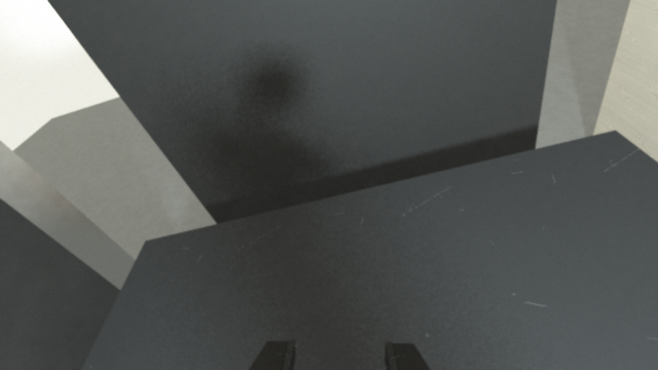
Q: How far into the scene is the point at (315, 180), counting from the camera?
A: 73.5 centimeters
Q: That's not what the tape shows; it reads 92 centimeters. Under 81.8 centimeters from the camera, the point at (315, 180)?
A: No
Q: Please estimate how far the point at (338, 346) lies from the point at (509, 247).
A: 26.5 centimeters
